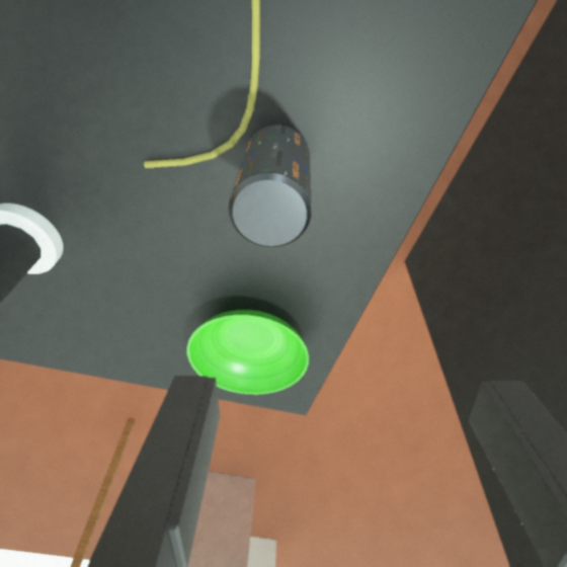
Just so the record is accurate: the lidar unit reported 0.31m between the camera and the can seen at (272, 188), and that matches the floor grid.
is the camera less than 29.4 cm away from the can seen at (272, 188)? nope
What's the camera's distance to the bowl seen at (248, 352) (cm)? The camera sees the bowl seen at (248, 352) at a depth of 64.2 cm.
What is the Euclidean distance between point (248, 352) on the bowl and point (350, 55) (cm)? The 3D distance between point (248, 352) on the bowl and point (350, 55) comes to 45.5 cm.
